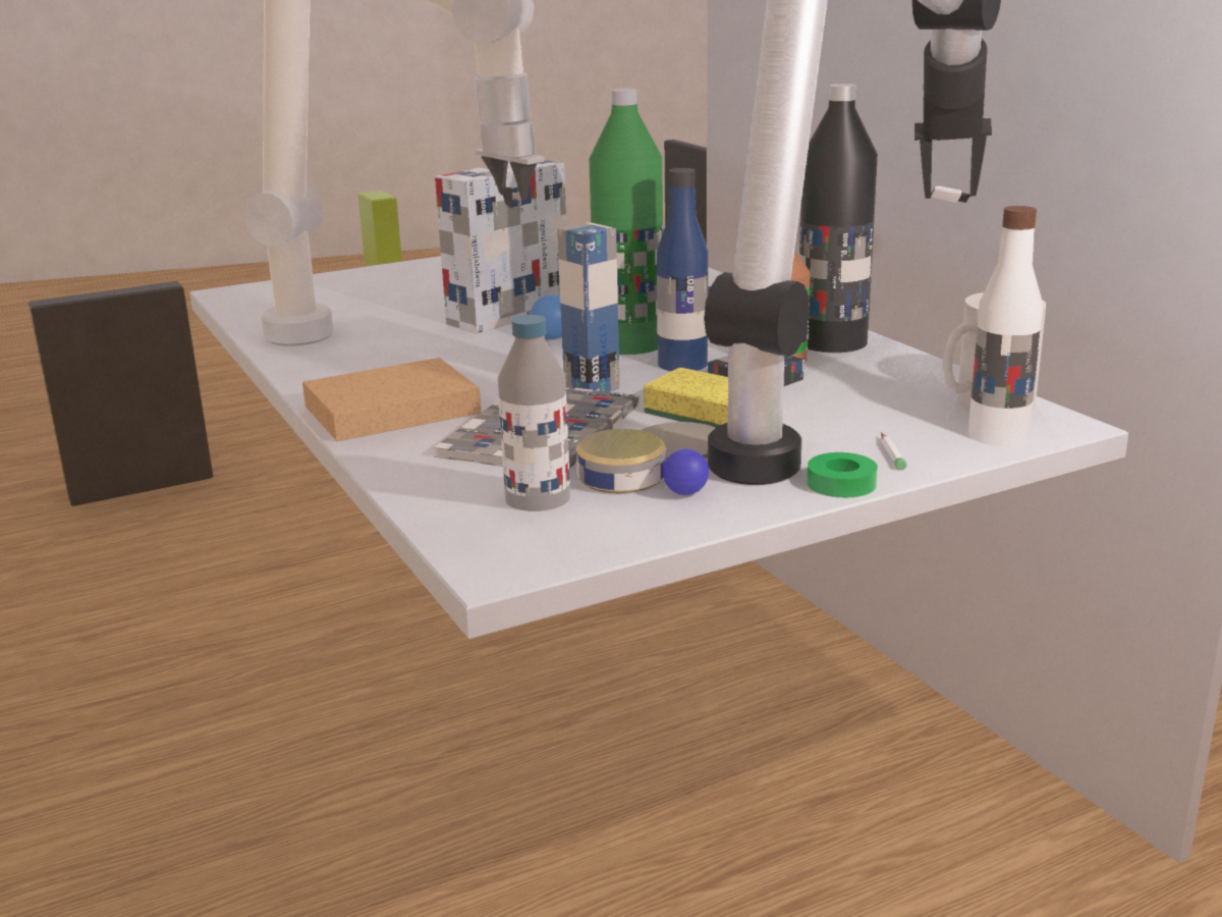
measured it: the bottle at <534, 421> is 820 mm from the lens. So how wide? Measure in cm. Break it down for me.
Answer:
Depth ~ 82.0 cm, as given
Edge pixels: (500, 414), (566, 411)
Size in pixels = sqrt((566 - 500)**2 + (414 - 411)**2) = 66 px
Focal length ~ 1290 px
Physical size = depth * size in pixels / focal length = 82.0 * 66 / 1290 = 4.2 cm
